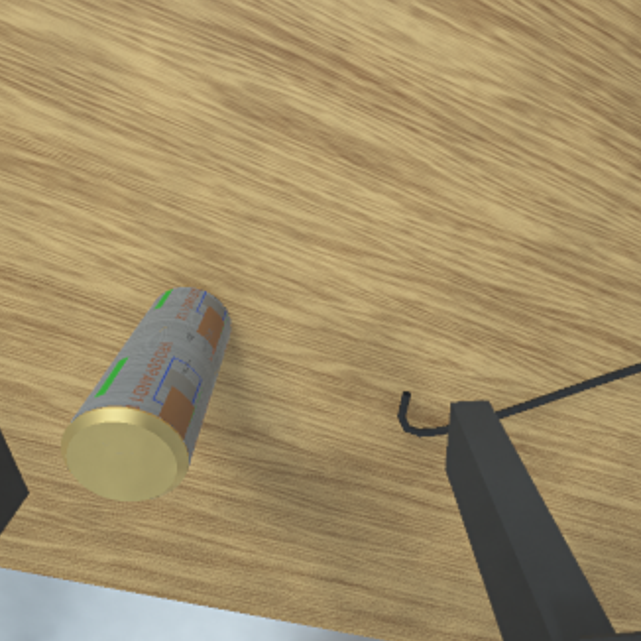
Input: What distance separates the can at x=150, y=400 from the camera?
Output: about 0.205 m
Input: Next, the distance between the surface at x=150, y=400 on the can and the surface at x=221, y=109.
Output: about 0.162 m
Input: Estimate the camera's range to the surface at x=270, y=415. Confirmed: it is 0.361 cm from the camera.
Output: I think there's been a mix-up: it looks like 0.361 m, not 0.361 cm.
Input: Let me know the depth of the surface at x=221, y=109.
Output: about 0.266 m
